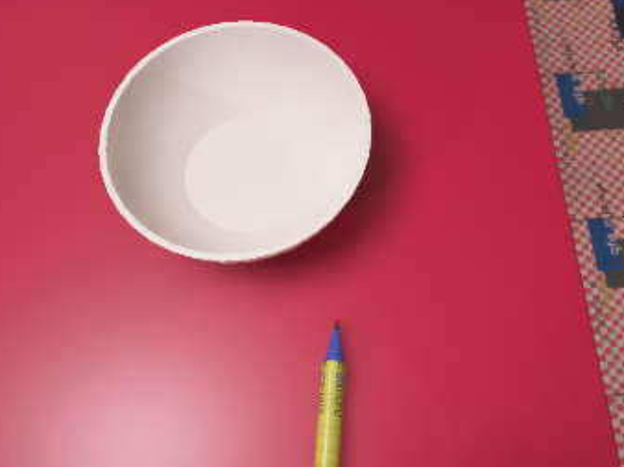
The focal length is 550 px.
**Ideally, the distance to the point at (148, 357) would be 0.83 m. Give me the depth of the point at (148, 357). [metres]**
0.26 m.

